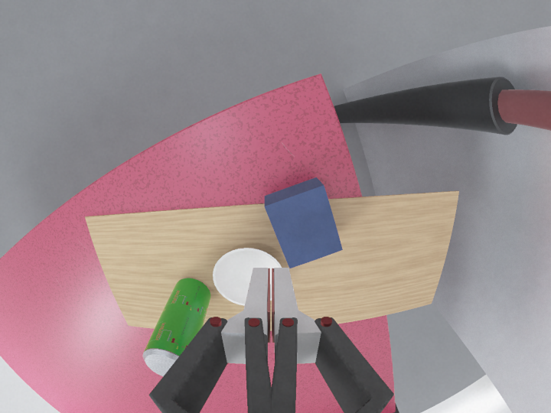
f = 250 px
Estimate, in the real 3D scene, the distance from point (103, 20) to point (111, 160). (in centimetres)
approximately 85.5cm
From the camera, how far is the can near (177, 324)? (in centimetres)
approximately 22.6cm
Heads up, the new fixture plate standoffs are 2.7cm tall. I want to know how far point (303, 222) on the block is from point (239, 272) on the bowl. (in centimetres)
approximately 11.7cm
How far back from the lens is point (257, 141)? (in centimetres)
approximately 26.2cm
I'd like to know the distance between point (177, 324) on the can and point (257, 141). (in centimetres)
approximately 21.7cm
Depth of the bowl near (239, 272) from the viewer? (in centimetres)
approximately 30.7cm
